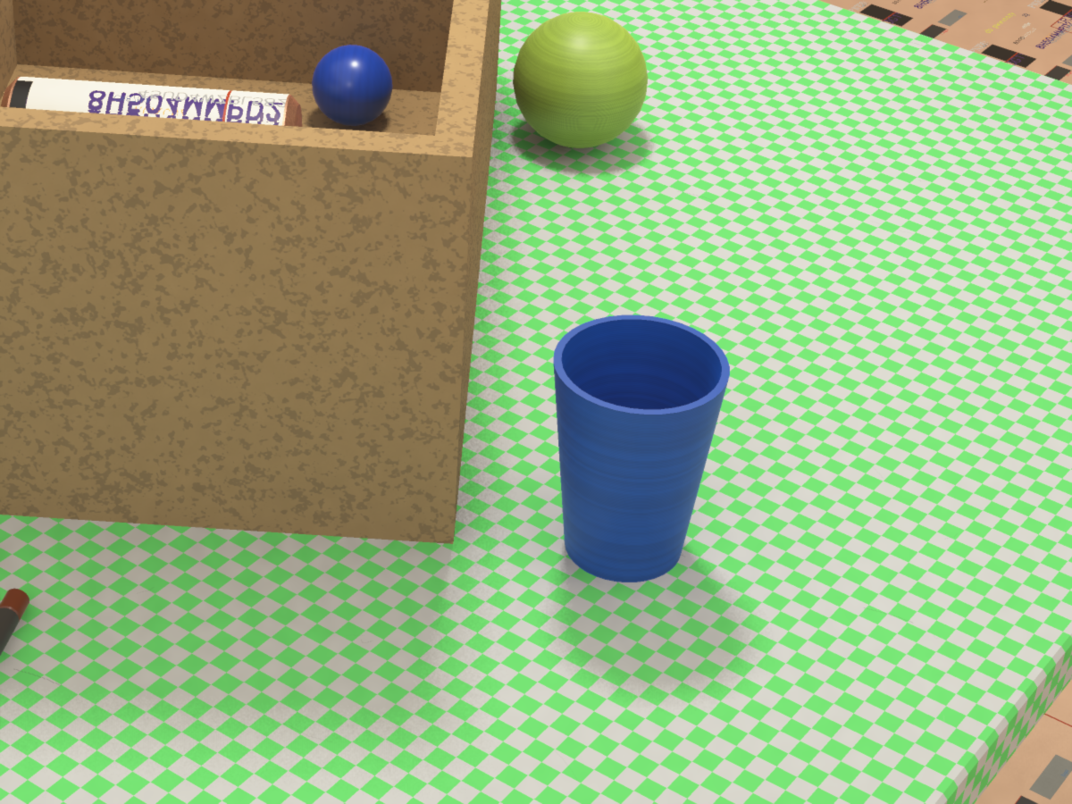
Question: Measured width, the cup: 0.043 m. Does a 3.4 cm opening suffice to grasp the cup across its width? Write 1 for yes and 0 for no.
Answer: 0

